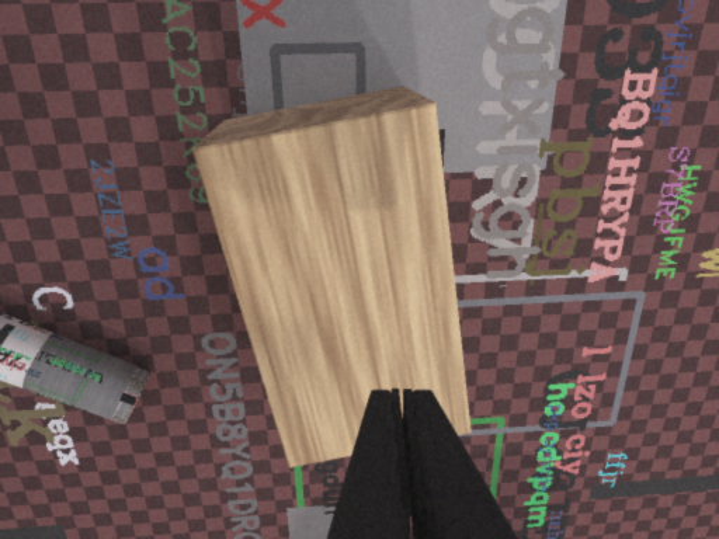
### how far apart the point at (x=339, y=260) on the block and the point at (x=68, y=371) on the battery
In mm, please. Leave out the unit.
112

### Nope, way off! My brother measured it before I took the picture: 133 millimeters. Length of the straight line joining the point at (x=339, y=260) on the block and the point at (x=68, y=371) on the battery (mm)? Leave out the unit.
133

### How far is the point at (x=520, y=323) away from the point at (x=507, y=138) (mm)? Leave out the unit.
89

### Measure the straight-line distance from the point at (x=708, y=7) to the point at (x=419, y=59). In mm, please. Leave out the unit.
112

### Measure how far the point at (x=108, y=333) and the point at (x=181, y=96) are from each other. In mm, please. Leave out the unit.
111

